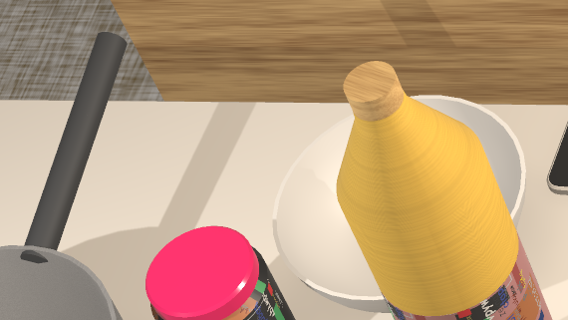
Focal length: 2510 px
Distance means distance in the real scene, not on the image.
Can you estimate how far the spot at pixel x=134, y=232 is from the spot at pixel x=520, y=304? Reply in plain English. A string stretched from the spot at pixel x=520, y=304 to the spot at pixel x=134, y=232 would measure 41 centimeters.
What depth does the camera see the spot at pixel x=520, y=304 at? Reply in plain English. The depth of the spot at pixel x=520, y=304 is 148 centimeters.
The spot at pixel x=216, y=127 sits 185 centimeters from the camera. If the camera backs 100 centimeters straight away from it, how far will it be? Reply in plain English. It works out to 285 centimeters.
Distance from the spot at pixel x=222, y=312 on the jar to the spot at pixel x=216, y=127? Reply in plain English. Taking depth into account, the spot at pixel x=222, y=312 on the jar and the spot at pixel x=216, y=127 are 27 centimeters apart.
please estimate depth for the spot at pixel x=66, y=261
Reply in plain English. The range from the camera to the spot at pixel x=66, y=261 is 165 centimeters.
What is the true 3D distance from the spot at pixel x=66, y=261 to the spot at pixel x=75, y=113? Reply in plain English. In the real scene, the spot at pixel x=66, y=261 and the spot at pixel x=75, y=113 are separated by 11 centimeters, point to point.
